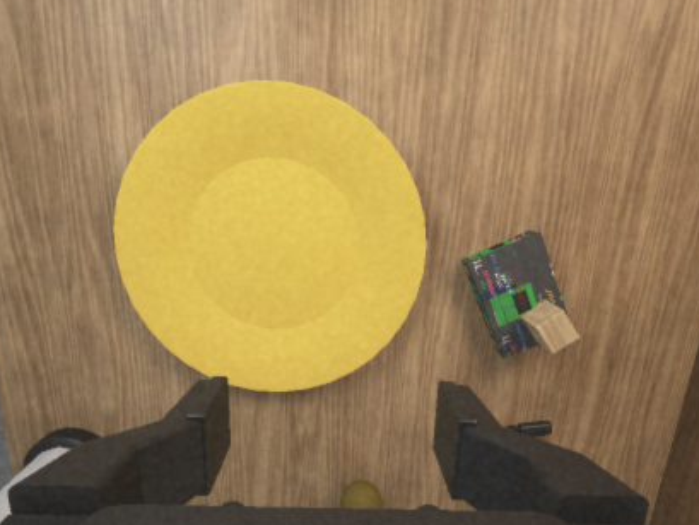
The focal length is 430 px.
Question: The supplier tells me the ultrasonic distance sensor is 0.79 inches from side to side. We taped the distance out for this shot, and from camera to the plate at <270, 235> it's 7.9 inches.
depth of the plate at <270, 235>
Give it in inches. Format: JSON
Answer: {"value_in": 7.9}

